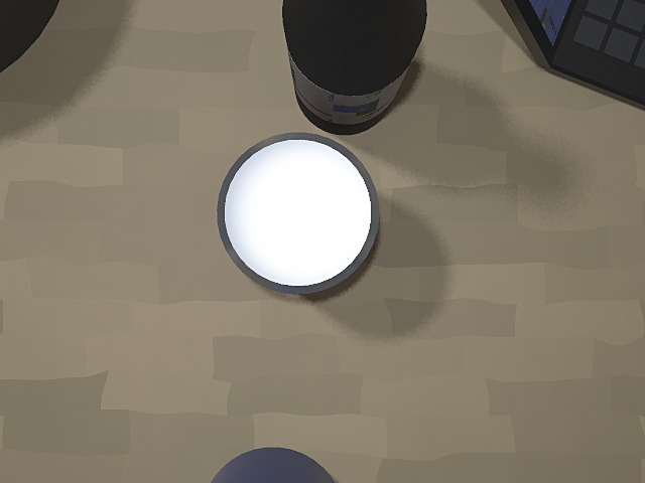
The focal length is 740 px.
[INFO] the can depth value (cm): 33.4
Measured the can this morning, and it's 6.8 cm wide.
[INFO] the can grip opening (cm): 6.8
